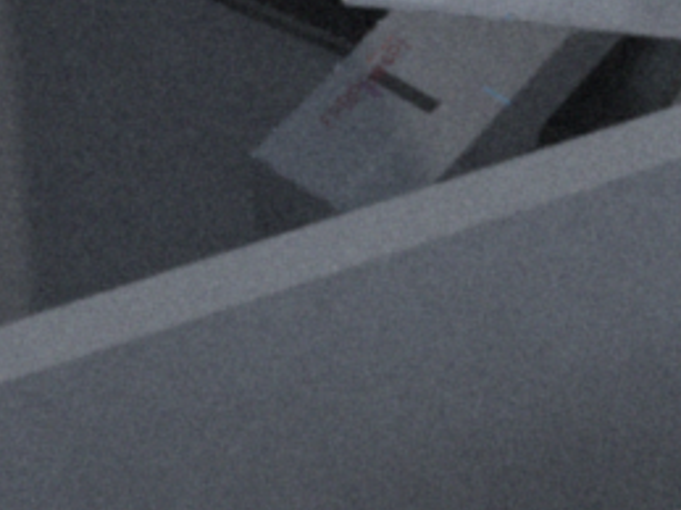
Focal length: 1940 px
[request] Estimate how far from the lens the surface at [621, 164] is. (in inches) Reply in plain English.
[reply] The surface at [621, 164] is at a depth of 14.7in.
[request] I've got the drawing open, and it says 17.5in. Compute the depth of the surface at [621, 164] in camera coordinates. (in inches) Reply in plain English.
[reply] The camera sees the surface at [621, 164] at a depth of 17.5in.
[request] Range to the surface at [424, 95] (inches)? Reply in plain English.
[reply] Measured from the camera, the surface at [424, 95] is 25.6in away.
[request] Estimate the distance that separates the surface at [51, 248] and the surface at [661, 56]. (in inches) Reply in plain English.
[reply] The 3D distance between the surface at [51, 248] and the surface at [661, 56] comes to 9.1in.
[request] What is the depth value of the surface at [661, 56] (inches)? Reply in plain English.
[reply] The range from the camera to the surface at [661, 56] is 27.8in.
